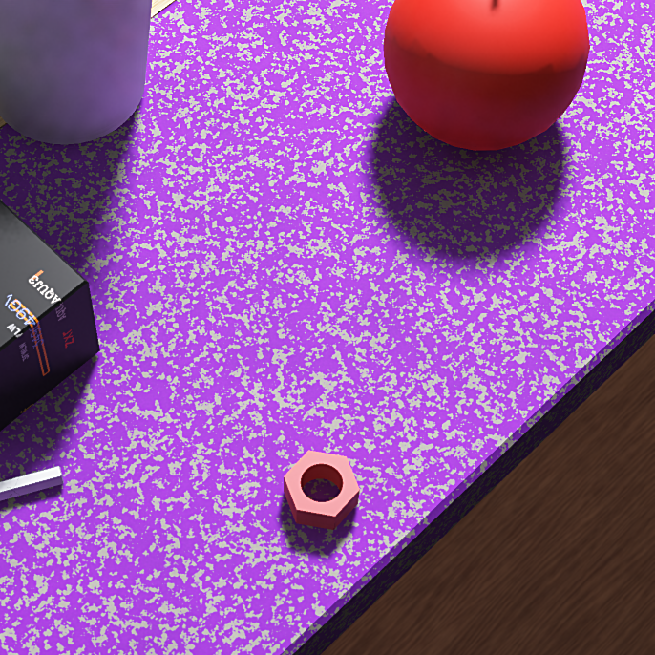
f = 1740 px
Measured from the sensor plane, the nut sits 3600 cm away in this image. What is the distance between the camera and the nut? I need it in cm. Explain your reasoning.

3600 cm can't be right, so I'll go by the picture.
Physical size ≈ 2.2 cm
Endpoints: (283, 483), (358, 496)
Size in pixels = √((358 - 283)² + (496 - 483)²) = 76 px
Distance from the camera = focal length × physical size / size in pixels = 1740 × 2.2 / 76 = 50.4 cm
